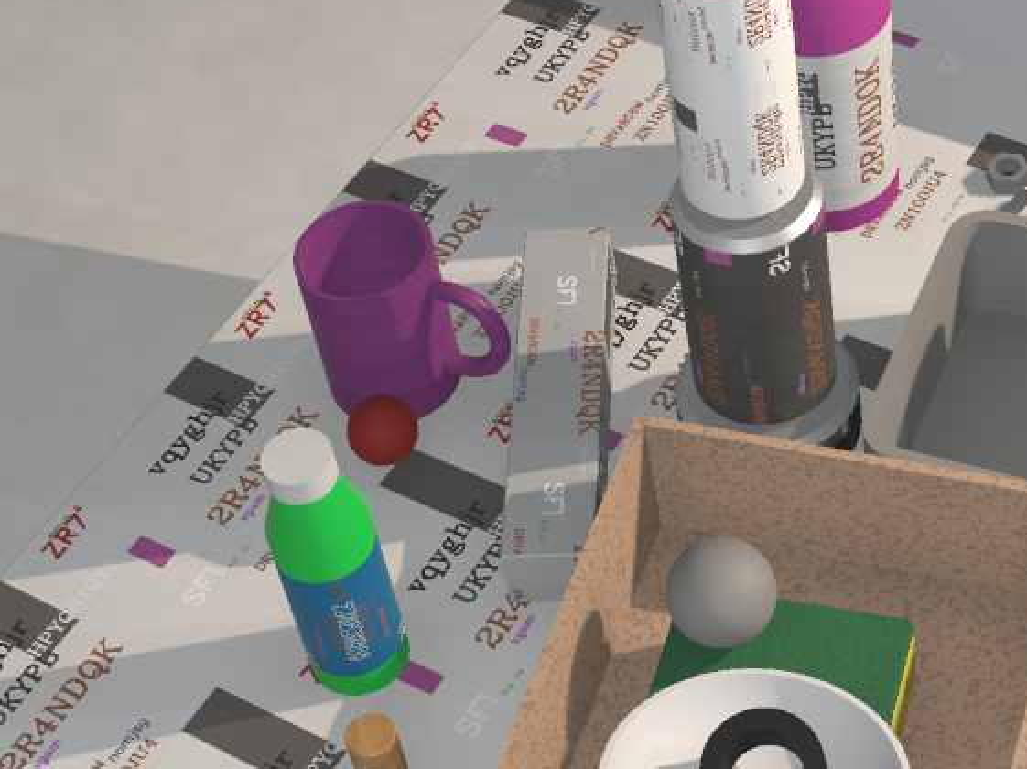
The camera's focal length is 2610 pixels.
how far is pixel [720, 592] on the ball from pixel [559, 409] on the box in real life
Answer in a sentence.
A string stretched from pixel [559, 409] on the box to pixel [720, 592] on the ball would measure 17.2 cm.
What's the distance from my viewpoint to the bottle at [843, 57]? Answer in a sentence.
The range from the camera to the bottle at [843, 57] is 121.9 cm.
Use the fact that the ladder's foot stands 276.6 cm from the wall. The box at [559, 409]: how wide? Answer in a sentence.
The box at [559, 409] has a width of 4.5 cm.
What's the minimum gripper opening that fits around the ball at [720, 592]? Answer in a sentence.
Measured across, the ball at [720, 592] comes to 4.4 cm.
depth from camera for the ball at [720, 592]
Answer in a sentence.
Along the camera's viewing axis, the ball at [720, 592] is 106.1 cm out.
